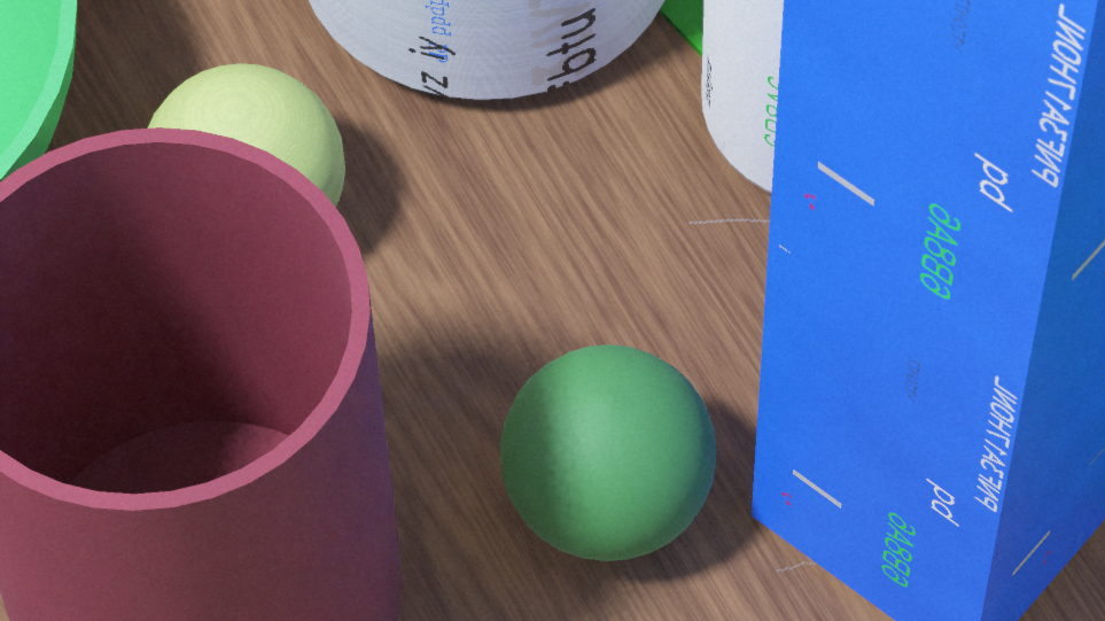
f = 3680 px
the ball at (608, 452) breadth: 4 cm.
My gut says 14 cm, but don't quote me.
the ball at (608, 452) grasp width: 4 cm.
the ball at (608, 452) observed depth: 67.2 cm.
